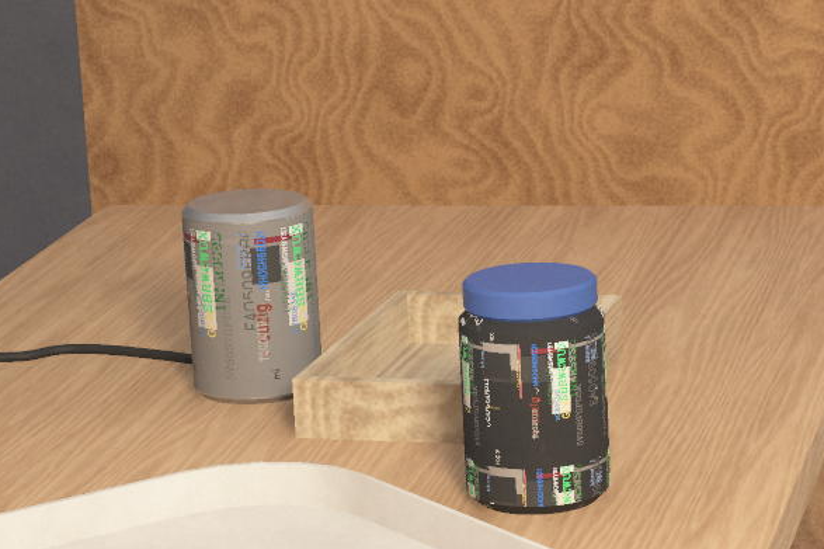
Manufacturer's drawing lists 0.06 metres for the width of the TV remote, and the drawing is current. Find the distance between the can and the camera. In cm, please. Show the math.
True size ≈ 7.2 cm
Opposite edges: (188, 300), (316, 292)
Size in the image = √((316 - 188)² + (300 - 292)²) = 128 px
Focal length ≈ 3400 px
Depth = focal length · true size / size in the image = 3400 · 7.2 / 128 = 191.2 cm
